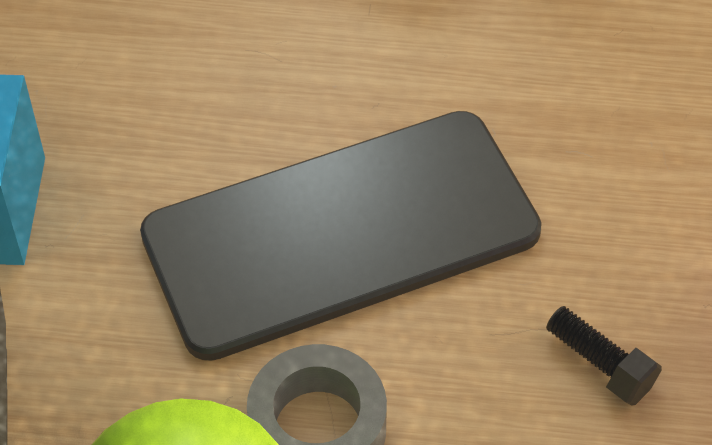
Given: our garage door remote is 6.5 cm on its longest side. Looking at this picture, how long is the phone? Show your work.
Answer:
Distance ≈ 66.6 cm
Edges: (163, 293), (511, 169)
Size in the image = √((511 - 163)² + (293 - 169)²) = 369 px
Focal length ≈ 1660 px
True size = distance × size in the image / focal length = 66.6 × 369 / 1660 = 14.8 cm
